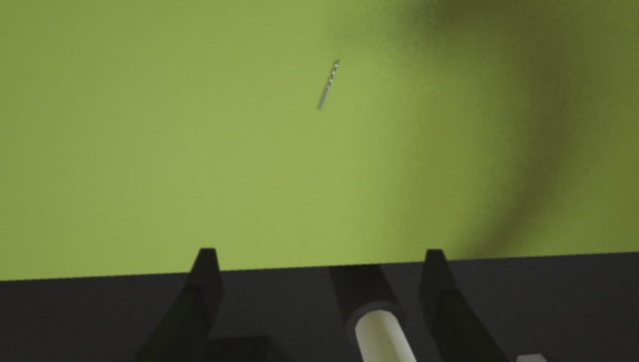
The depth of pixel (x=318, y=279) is 145.8 cm.
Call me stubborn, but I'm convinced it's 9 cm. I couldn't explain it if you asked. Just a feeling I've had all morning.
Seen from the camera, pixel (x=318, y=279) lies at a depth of 145.8 cm.
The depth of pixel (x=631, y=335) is 185.7 cm.
